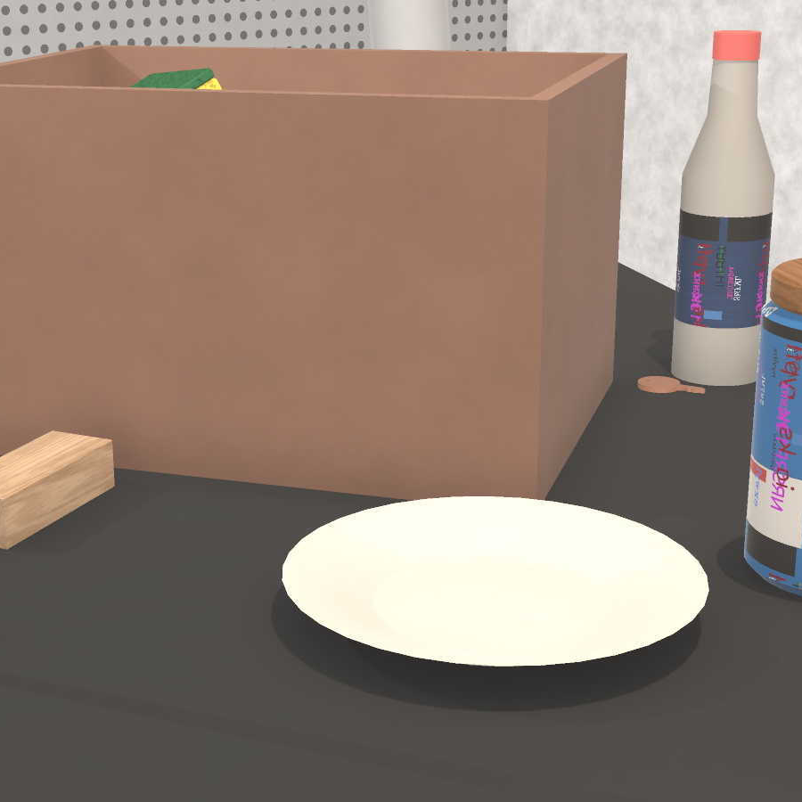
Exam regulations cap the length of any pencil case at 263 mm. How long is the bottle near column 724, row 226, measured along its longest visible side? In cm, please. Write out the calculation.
Distance from the camera ≈ 105.7 cm
Edge pixels: (715, 385), (737, 30)
Size in the image = √((737 − 715)² + (385 − 30)²) = 356 px
Focal length ≈ 1610 px
True size = distance from the camera × size in the image / focal length = 105.7 × 356 / 1610 = 23.4 cm
